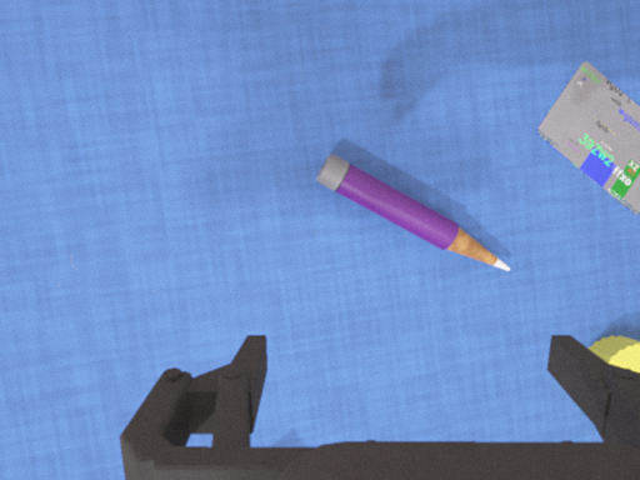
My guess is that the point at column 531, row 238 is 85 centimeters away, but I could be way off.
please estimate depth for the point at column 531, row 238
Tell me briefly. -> Maybe 29.1 centimeters.
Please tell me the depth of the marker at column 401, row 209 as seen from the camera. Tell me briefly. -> Somewhere near 26.1 centimeters.
